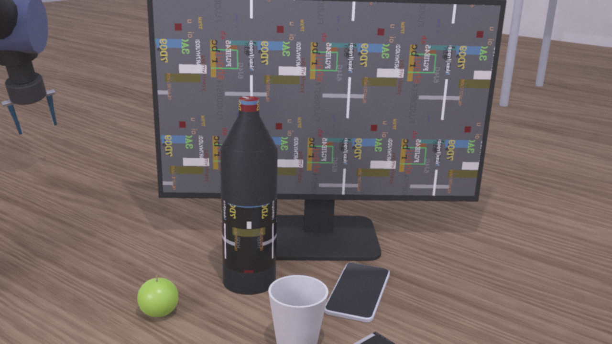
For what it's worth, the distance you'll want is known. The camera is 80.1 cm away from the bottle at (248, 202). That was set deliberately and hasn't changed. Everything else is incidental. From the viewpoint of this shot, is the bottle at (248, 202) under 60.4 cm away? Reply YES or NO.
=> NO
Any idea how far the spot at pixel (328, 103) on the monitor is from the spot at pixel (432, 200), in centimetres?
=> 22.6 cm
